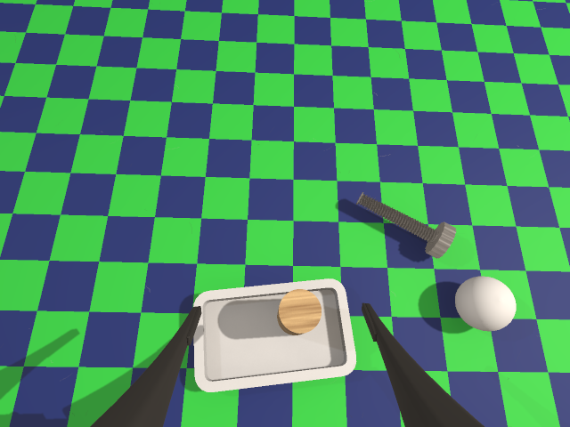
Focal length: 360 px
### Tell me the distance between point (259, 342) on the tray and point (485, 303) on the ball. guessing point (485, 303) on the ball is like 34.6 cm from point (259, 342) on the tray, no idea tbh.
Straight line: 16.3 cm.

